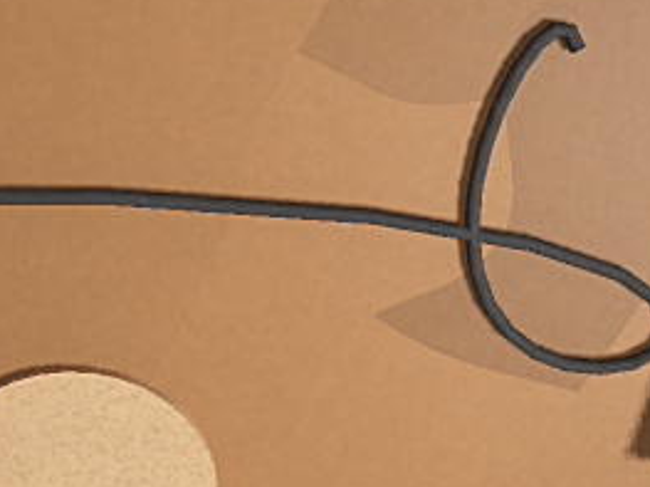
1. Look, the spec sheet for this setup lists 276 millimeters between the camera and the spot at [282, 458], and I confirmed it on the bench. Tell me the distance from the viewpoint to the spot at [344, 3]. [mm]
231
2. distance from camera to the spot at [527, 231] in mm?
256
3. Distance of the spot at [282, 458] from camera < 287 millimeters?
Yes
